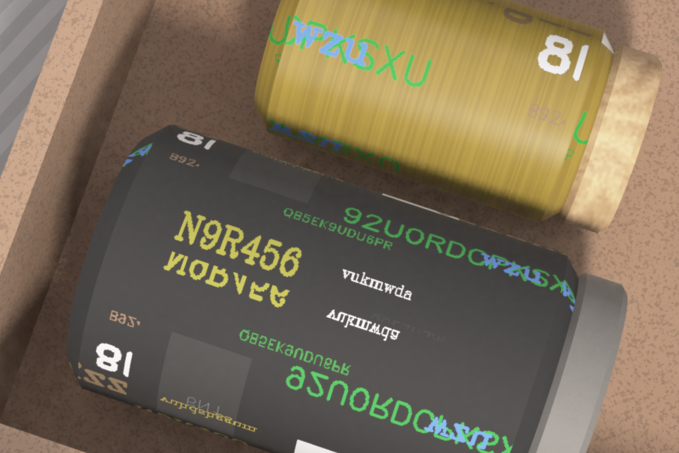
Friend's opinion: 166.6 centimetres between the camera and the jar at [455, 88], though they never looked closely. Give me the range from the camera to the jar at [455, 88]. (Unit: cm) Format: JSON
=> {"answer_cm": 54.2}
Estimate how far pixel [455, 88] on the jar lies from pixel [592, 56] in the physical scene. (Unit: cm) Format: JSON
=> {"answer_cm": 4.2}
